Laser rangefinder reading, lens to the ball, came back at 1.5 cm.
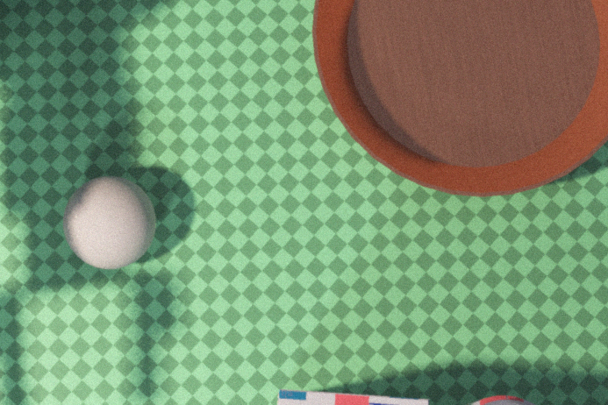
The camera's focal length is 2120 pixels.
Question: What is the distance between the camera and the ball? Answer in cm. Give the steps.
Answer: 1.5 cm can't be right, so I'll go by the picture.
True span ≈ 6.5 cm
Opposite edges: (63, 222), (155, 222)
Span in pixels = 155 - 63 = 92 px
Depth = focal length · true span / span in pixels = 2120 · 6.5 / 92 = 149.8 cm
